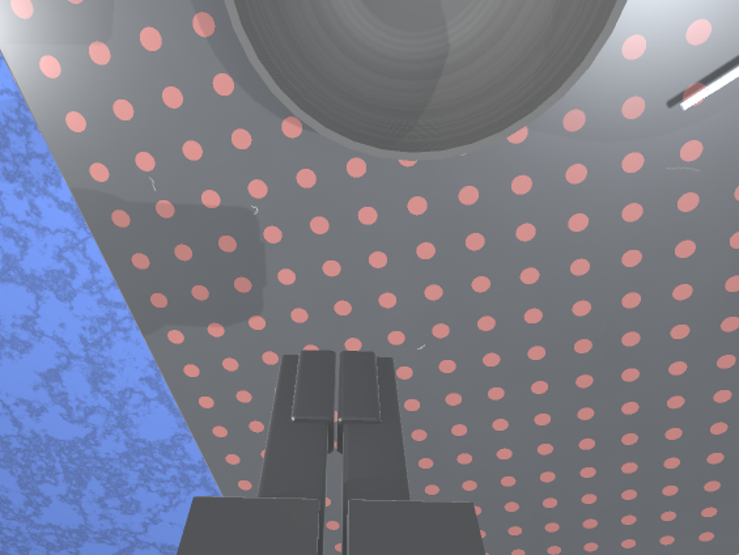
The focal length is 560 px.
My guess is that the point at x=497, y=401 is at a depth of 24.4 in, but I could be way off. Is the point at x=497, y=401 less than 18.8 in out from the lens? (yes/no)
Yes.

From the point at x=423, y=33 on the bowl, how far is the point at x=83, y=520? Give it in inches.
65.7 in.

